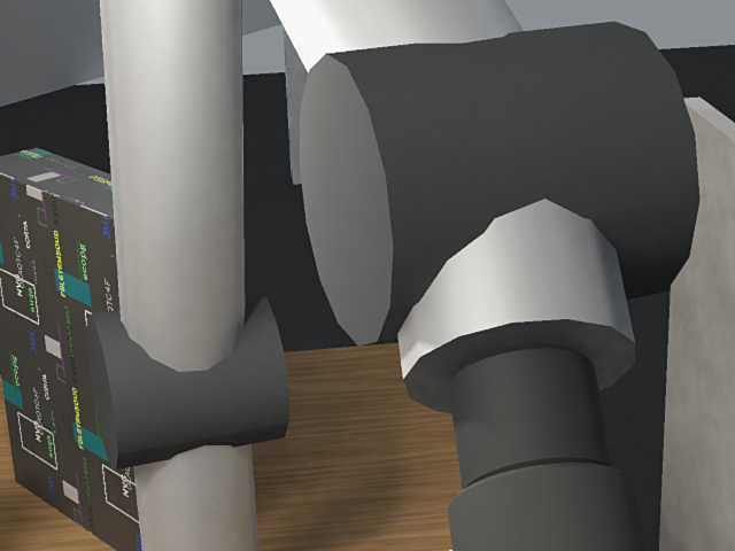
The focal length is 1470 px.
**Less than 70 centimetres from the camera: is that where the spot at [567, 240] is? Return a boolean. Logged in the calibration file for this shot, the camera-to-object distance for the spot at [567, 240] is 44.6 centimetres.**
True

